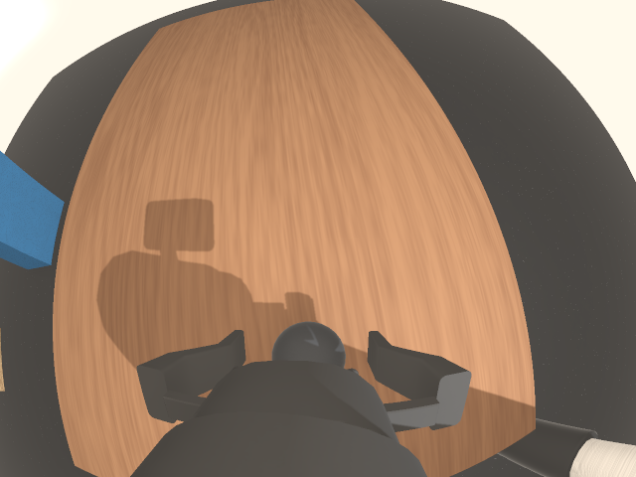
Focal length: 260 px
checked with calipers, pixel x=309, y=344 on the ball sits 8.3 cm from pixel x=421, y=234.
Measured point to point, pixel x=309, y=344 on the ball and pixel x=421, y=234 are 8.3 cm apart.
